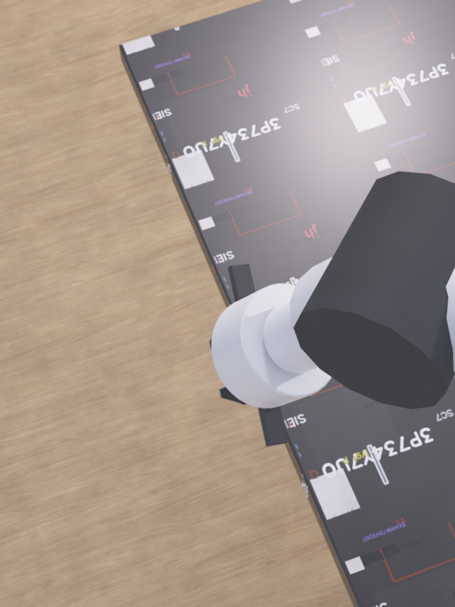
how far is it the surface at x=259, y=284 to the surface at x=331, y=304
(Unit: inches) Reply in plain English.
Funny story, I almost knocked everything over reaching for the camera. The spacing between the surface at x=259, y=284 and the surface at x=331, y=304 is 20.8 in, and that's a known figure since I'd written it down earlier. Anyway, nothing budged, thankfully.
20.8 in
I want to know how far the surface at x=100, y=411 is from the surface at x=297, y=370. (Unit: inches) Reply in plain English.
I get 54.6 in.
